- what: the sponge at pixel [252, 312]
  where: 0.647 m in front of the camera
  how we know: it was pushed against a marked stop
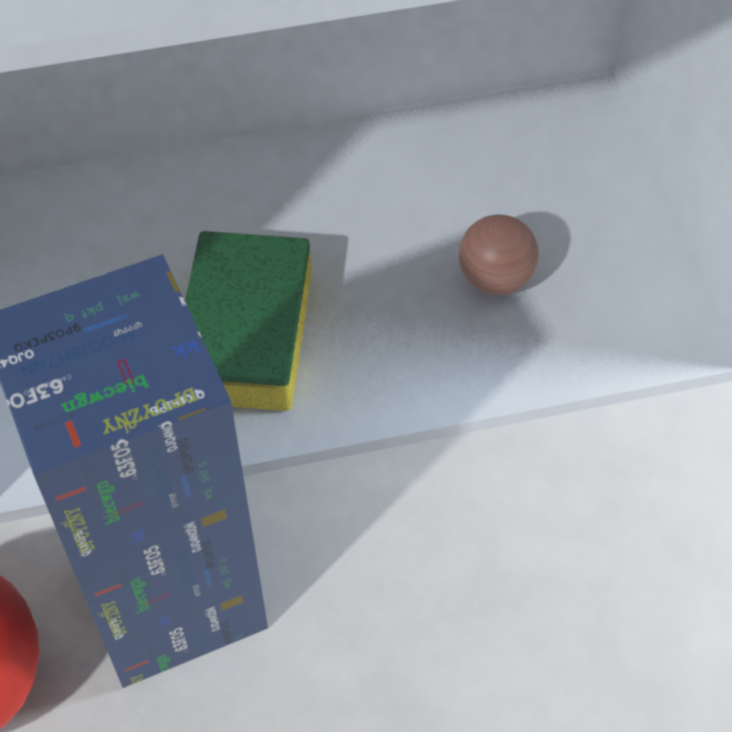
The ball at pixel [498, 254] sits 0.656 m from the camera.
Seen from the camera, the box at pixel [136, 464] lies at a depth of 0.452 m.
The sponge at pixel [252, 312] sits 0.647 m from the camera.
